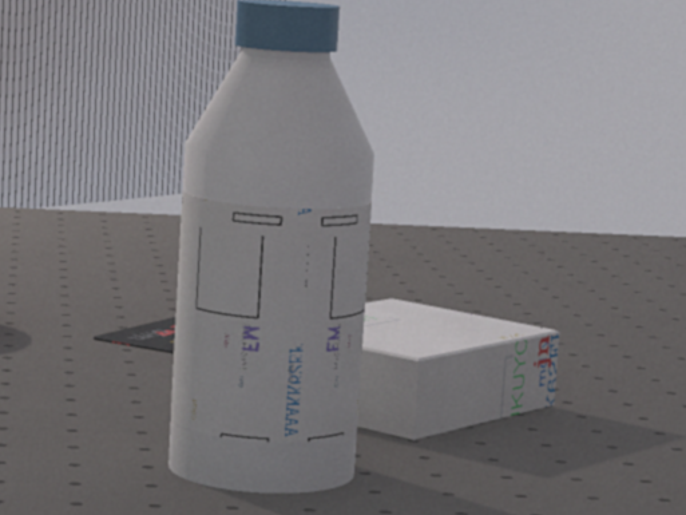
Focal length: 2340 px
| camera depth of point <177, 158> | 605.1 cm |
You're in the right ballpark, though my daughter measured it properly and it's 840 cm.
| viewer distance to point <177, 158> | 840 cm |
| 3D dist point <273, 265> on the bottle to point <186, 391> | 6.7 cm |
